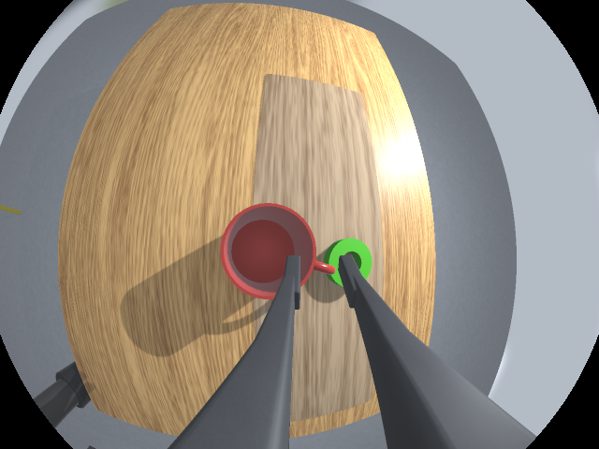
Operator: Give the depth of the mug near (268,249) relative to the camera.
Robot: I'd say 24.9 centimetres.
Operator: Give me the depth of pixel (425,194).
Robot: It's 34.5 centimetres away.
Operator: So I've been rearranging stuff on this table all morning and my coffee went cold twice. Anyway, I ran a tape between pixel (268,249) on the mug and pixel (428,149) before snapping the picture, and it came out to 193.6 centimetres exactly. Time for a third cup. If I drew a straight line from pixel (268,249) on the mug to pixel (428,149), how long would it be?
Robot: That's given as 193.6 centimetres.
